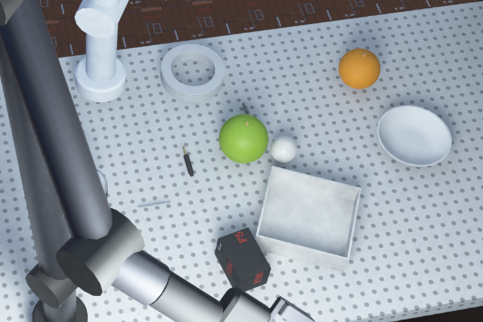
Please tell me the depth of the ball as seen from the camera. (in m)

The camera sees the ball at a depth of 1.73 m.

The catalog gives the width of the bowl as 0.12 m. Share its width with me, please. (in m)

The width of the bowl is 0.12 m.

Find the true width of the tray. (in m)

The tray has a width of 0.14 m.

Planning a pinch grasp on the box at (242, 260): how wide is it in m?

Edge to edge, the box at (242, 260) spans 0.06 m.

